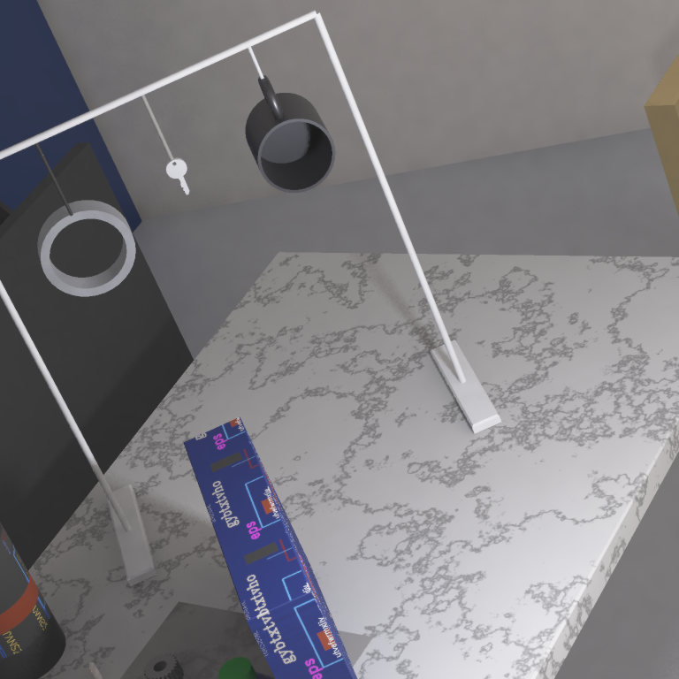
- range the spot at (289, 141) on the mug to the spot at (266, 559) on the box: 0.48 m
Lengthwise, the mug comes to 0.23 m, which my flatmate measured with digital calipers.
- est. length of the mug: 0.23 m
